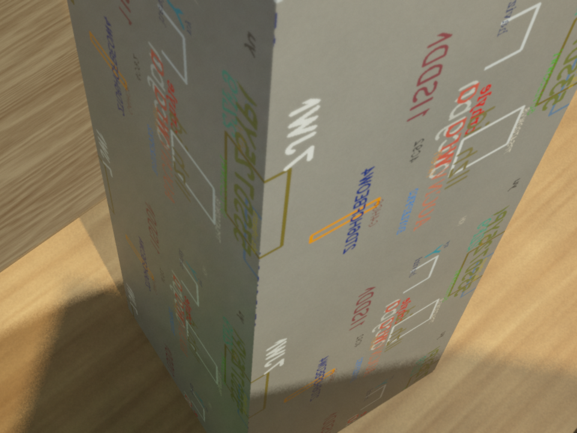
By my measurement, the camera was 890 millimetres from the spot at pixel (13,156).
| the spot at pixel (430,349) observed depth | 239 millimetres |
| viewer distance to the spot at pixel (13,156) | 890 millimetres |
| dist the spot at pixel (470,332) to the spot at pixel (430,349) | 33 millimetres |
